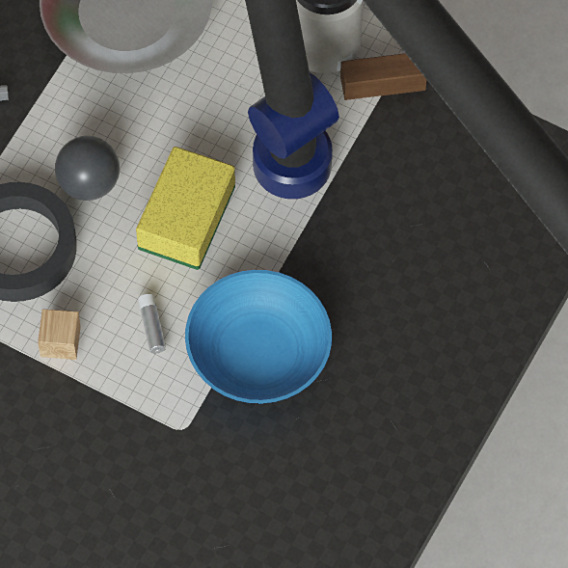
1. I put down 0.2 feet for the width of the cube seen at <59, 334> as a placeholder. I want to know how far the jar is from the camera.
6.8 feet
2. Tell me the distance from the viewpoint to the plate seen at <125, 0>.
7.3 feet
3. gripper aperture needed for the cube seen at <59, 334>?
0.1 feet
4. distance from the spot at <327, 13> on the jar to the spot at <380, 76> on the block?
0.3 feet
